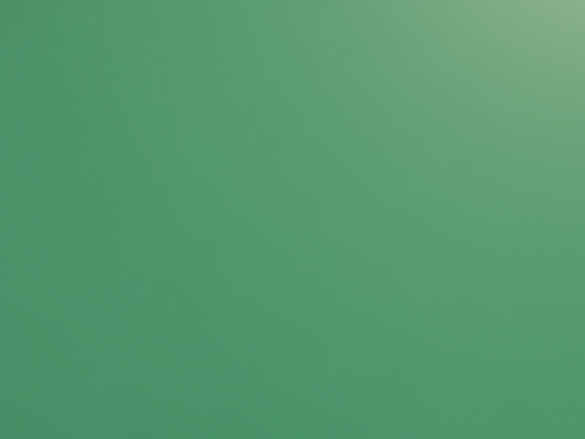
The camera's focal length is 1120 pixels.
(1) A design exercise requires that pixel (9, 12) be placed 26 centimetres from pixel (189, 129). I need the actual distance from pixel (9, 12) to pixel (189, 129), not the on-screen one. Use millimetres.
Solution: 32 mm
